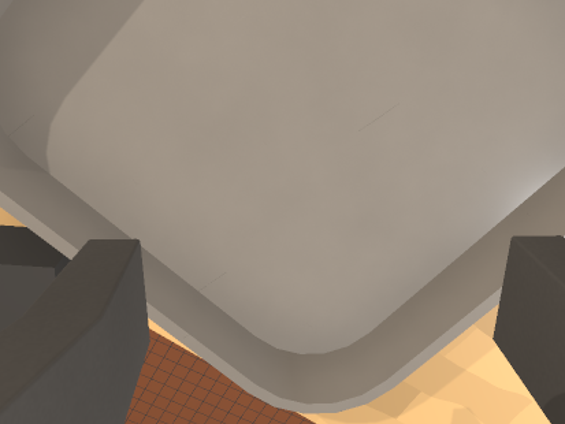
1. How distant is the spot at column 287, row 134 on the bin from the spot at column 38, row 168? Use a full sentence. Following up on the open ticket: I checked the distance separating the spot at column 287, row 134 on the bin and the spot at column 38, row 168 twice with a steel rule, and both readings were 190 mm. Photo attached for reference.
As the crow flies, the spot at column 287, row 134 on the bin to the spot at column 38, row 168 is 190 mm.
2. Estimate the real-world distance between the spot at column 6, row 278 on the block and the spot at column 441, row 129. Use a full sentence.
In the real scene, the spot at column 6, row 278 on the block and the spot at column 441, row 129 are separated by 333 mm, point to point.
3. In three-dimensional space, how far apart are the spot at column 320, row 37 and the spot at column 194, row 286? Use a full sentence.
Going straight from the spot at column 320, row 37 to the spot at column 194, row 286 covers 221 mm.
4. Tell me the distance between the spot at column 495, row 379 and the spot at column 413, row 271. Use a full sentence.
The vector from the spot at column 495, row 379 to the spot at column 413, row 271 has a length of 144 mm.
